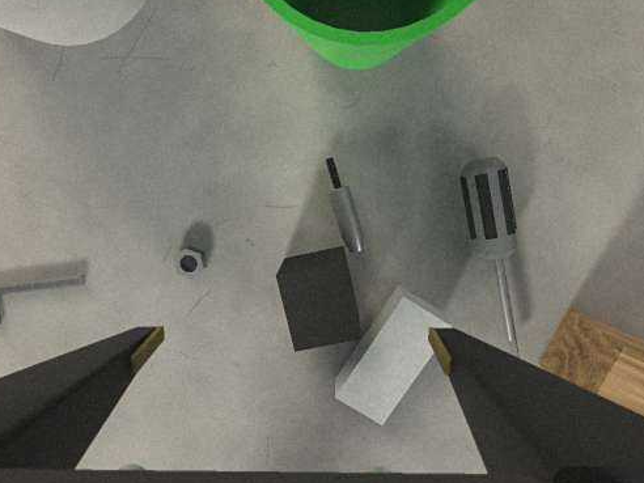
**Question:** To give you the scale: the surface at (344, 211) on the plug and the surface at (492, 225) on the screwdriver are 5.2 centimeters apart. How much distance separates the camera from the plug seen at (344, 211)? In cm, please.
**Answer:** 17.9

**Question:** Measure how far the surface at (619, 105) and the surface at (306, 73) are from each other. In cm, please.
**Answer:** 11.3

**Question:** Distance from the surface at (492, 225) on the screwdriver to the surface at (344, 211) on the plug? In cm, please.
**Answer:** 5.2

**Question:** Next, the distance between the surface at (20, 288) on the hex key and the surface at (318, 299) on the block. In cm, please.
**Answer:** 12.3

